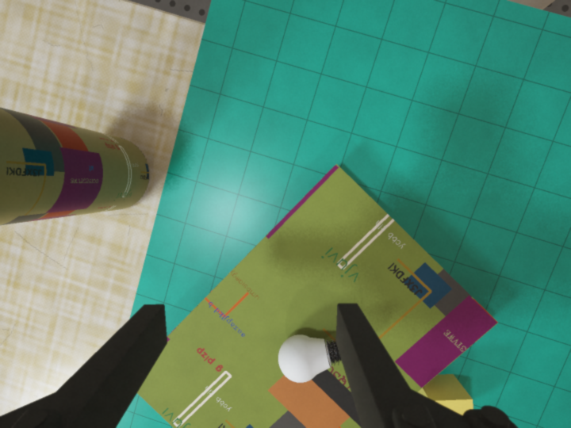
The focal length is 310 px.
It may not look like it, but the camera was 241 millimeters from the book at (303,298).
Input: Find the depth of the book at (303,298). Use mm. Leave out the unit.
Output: 241
